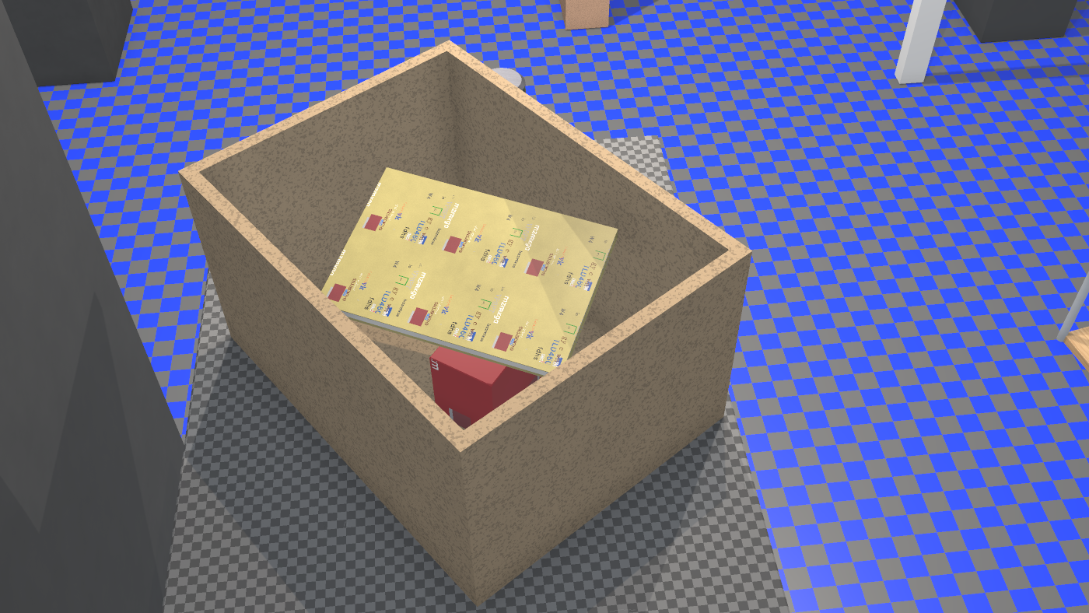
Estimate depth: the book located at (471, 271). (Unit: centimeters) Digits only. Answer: 98.3
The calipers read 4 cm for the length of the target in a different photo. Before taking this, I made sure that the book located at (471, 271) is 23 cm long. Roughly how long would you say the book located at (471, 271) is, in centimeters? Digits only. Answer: 23
